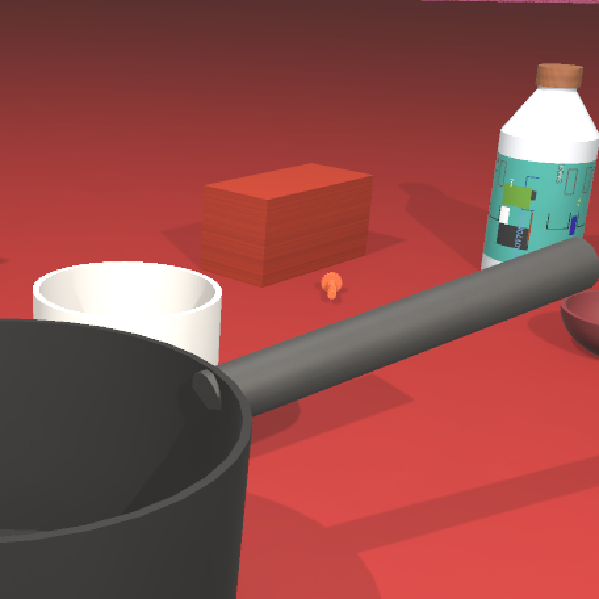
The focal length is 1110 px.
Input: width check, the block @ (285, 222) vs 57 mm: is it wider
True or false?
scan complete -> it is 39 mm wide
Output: false
